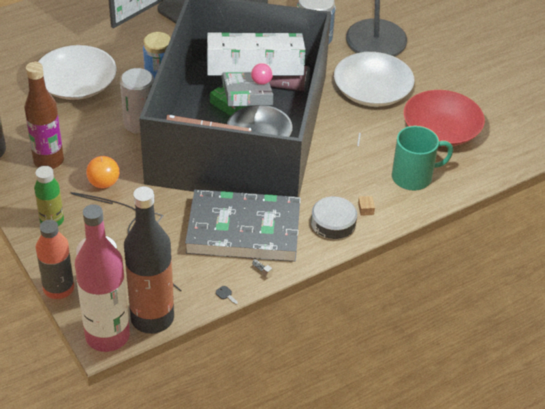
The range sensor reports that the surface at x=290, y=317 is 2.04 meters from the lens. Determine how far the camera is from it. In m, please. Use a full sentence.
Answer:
The surface at x=290, y=317 has a depth from the camera of 2.04 meters.
